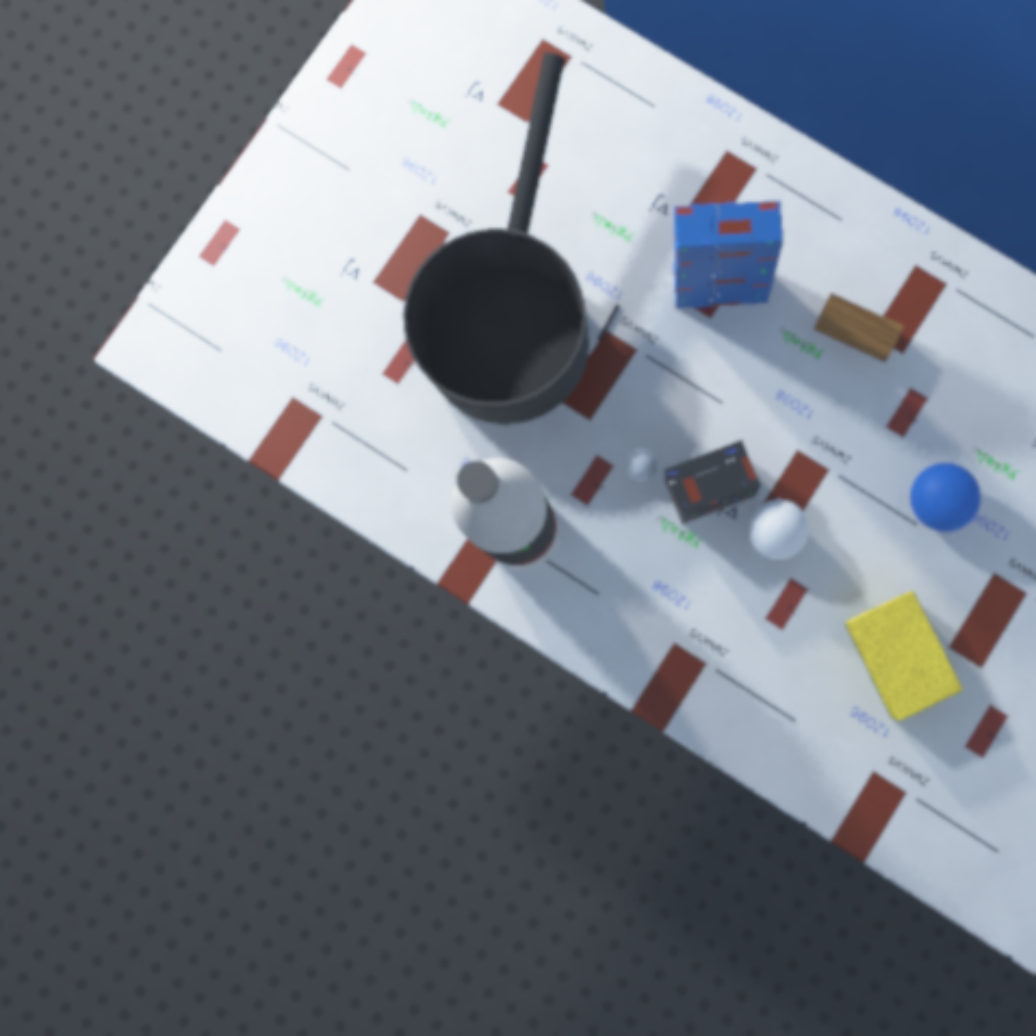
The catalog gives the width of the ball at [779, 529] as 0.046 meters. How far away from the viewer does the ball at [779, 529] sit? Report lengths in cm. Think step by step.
Real size: about 4.6 cm, as given
Edges: (750, 529), (807, 529)
Size in the image = 807 - 750 = 57 px
Focal length: about 1270 px
Depth = focal length * real size / size in the image = 1270 * 4.6 / 57 = 102.5 cm
